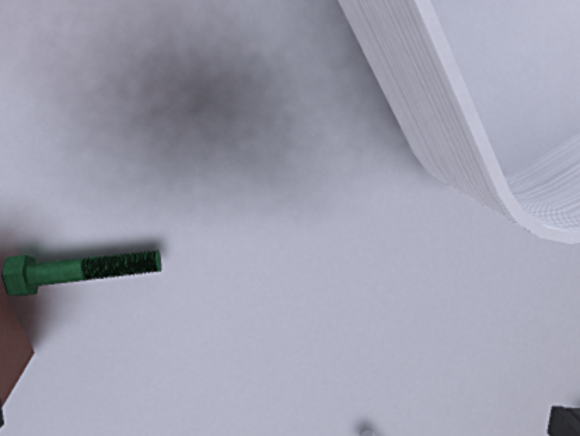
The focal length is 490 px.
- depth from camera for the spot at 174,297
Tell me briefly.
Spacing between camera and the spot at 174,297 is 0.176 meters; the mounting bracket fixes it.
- No need to estimate: it's 0.176 meters.
